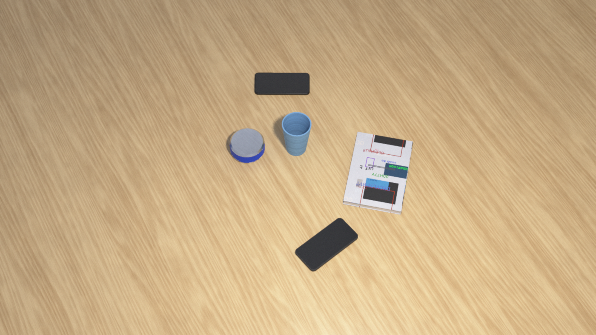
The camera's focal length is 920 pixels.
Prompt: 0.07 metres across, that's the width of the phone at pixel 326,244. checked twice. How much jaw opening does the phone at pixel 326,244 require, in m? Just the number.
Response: 0.07

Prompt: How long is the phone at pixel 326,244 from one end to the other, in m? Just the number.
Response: 0.15

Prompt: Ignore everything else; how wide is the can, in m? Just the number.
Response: 0.09

